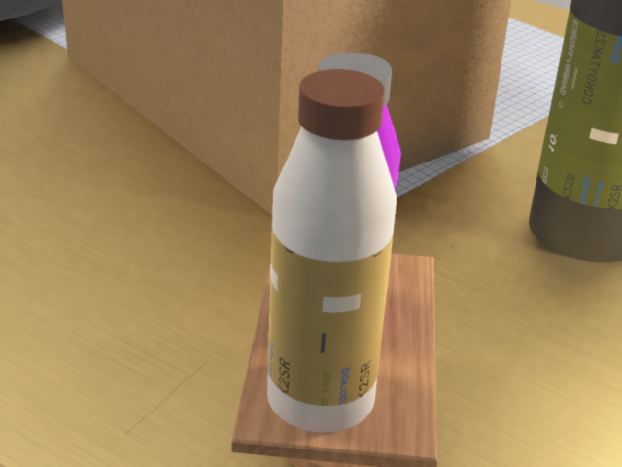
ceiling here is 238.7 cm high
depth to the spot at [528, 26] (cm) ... 96.6
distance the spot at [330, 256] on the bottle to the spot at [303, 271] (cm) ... 1.3
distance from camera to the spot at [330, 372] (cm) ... 40.4
